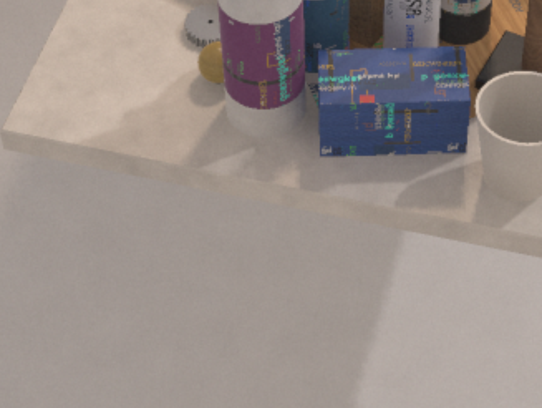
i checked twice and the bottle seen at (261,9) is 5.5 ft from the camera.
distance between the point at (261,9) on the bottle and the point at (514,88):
0.9 ft
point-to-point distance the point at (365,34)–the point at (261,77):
0.6 ft
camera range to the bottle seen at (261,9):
5.5 ft
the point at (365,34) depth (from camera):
6.2 ft
